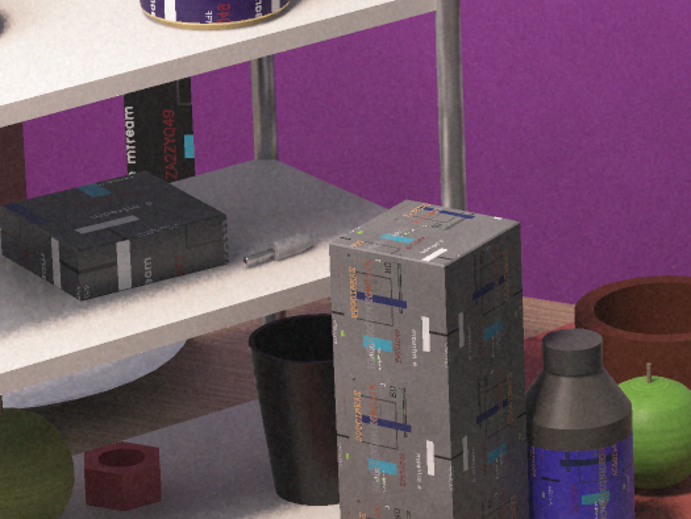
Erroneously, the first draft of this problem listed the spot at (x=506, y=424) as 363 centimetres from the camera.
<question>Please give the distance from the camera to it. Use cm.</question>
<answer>I'd estimate 304 centimetres.</answer>
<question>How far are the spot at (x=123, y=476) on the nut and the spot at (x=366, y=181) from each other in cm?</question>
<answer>About 66 centimetres, straight-line.</answer>
